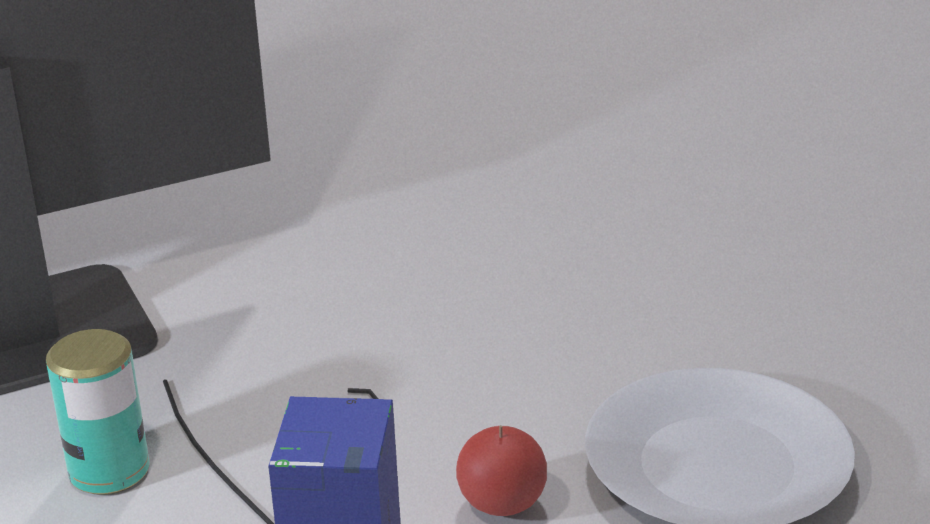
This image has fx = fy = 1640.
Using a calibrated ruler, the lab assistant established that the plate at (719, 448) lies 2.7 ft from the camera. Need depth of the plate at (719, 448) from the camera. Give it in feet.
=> 2.7 ft
